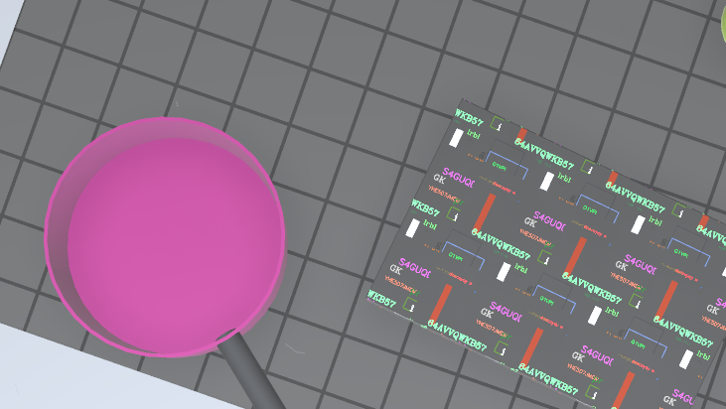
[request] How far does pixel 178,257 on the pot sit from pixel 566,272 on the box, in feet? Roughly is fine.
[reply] 1 ft.
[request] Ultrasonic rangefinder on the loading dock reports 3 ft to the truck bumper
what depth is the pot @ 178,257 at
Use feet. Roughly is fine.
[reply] 8 ft.
